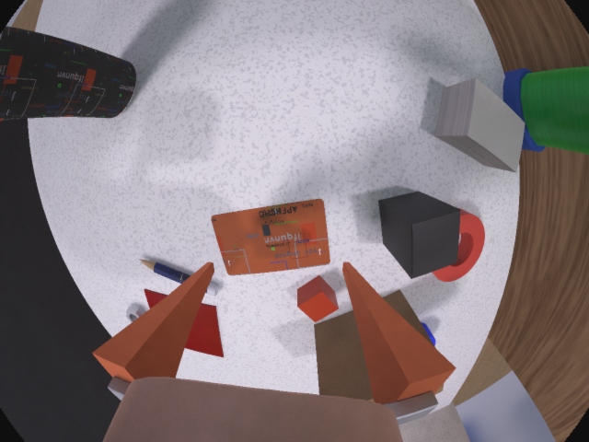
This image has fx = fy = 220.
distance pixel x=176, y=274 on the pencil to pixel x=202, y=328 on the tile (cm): 7.3
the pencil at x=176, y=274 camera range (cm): 16.7
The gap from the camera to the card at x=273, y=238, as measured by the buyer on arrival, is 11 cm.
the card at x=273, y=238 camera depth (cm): 11
